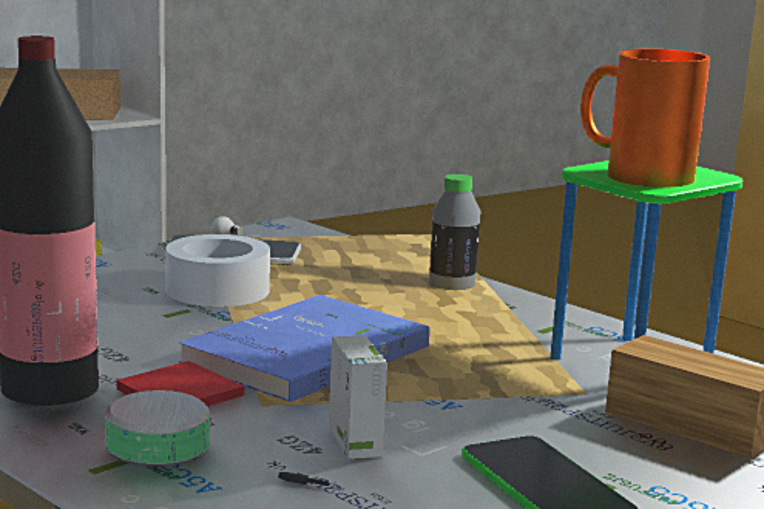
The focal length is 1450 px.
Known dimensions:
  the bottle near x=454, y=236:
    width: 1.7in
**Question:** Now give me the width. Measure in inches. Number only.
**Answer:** 1.7

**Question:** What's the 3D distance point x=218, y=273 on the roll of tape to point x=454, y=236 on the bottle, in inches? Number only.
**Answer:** 9.3

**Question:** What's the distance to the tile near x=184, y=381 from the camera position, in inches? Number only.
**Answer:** 45.6

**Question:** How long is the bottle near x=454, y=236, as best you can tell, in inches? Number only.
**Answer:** 4.4

